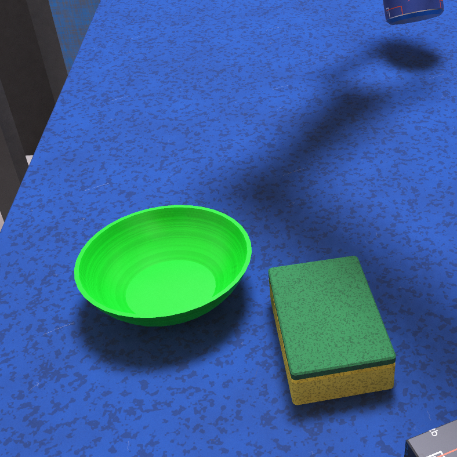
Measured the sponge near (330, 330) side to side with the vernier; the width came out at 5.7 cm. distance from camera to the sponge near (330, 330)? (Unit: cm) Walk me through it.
Physical span ≈ 5.7 cm (as stated)
Edge pixels: (279, 339), (380, 317)
Span in the image = sqrt((380 - 279)^2 + (339 - 317)^2) = 103 px
Focal length ≈ 680 px
Depth = focal length * physical span / span in the image = 680 * 5.7 / 103 = 37.6 cm
